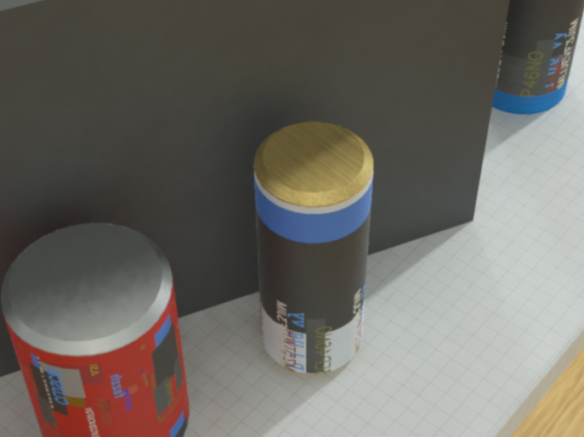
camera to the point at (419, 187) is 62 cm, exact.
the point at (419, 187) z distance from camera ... 62 cm.
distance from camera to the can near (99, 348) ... 46.9 cm.
